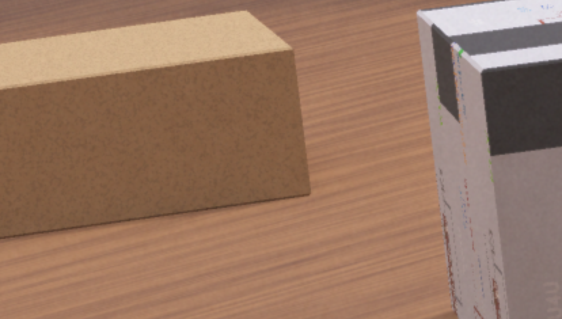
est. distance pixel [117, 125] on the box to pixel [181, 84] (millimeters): 23
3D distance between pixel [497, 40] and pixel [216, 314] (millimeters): 158
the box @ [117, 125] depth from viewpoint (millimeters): 1255
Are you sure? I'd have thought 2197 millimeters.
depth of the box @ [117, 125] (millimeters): 1255
